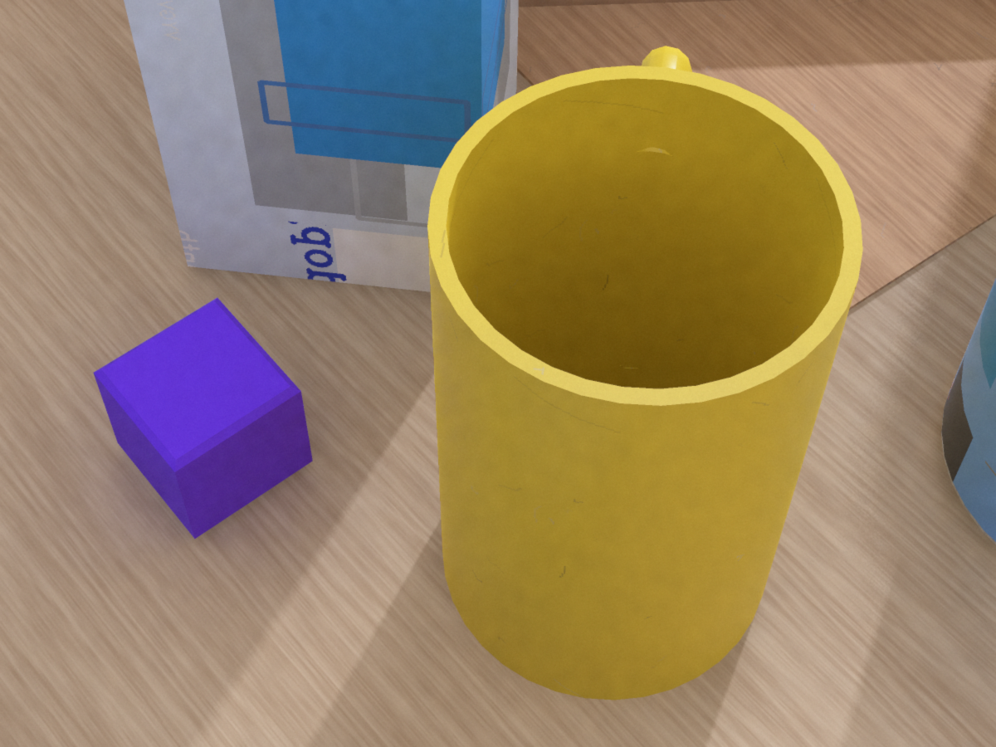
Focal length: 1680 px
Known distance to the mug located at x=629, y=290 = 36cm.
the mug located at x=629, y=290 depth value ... 36cm
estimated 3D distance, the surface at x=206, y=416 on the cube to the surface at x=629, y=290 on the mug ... 10cm
